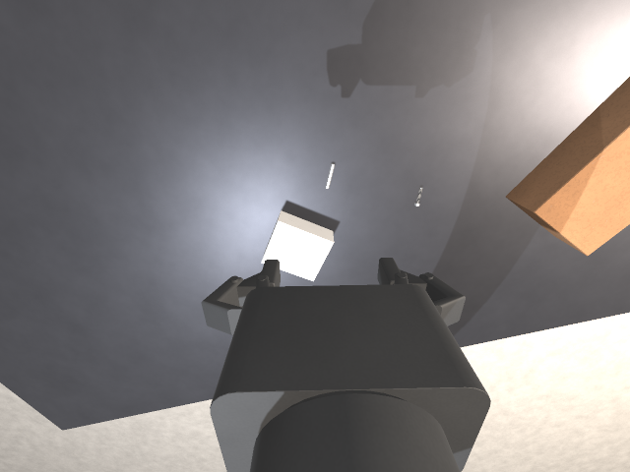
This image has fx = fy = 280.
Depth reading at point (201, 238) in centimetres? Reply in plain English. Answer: 39cm from the camera.
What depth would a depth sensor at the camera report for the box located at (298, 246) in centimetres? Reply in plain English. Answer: The box located at (298, 246) sits about 35.5cm away.
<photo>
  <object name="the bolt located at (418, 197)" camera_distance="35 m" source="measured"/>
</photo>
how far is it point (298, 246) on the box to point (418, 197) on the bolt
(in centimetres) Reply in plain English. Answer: ~16.5cm
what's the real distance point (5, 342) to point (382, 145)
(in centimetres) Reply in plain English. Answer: Around 71cm.
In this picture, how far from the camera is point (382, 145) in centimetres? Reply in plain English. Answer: Depth: 33cm.
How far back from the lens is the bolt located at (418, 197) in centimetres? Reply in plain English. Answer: That 35 m doesn't fit this picture. I'd estimate 35.4cm.
